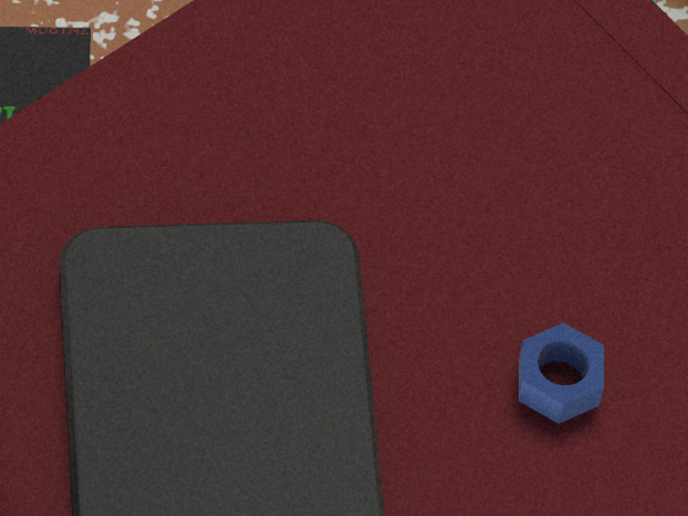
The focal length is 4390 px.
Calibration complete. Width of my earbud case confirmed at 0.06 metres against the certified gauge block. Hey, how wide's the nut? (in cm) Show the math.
Depth: about 104.5 cm
Endpoints: (519, 373), (603, 373)
Span in the image = 603 - 519 = 84 px
Physical span = depth * span in the image / focal length = 104.5 * 84 / 4390 = 2.0 cm
